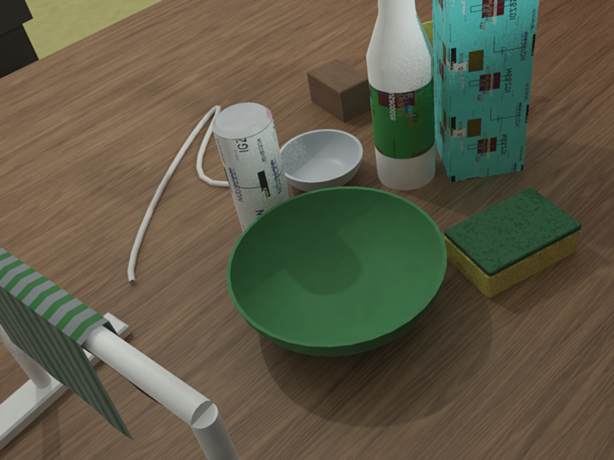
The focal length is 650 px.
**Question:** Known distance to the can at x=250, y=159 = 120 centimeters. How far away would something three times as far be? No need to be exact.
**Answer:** 360 centimeters

